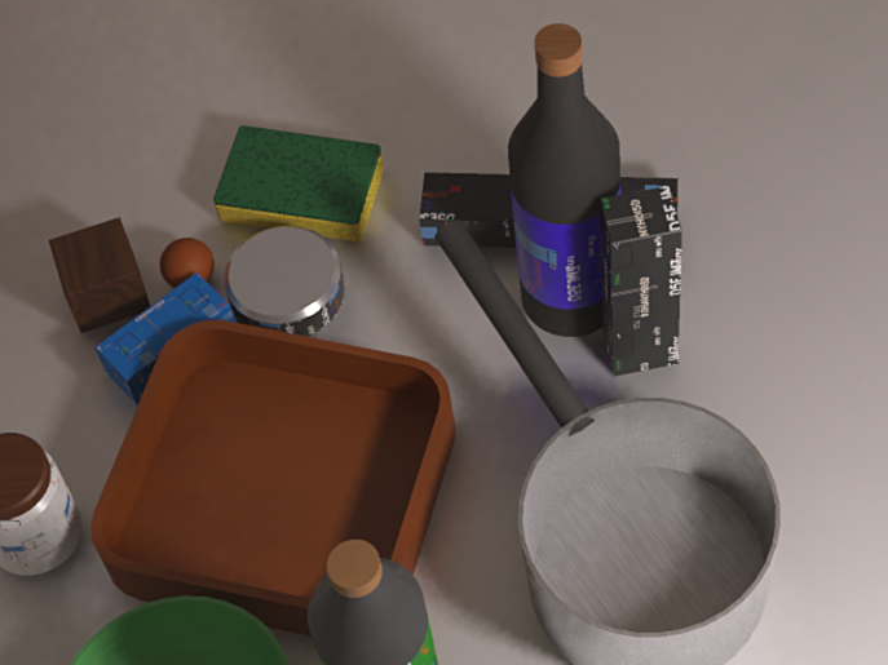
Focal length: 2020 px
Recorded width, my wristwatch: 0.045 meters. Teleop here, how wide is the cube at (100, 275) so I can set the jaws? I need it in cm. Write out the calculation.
Distance ≈ 145.7 cm
Edge pixels: (63, 287), (136, 262)
Size in the image = √((136 - 63)² + (287 - 262)²) = 77 px
True size = distance × size in the image / focal length = 145.7 × 77 / 2020 = 5.6 cm
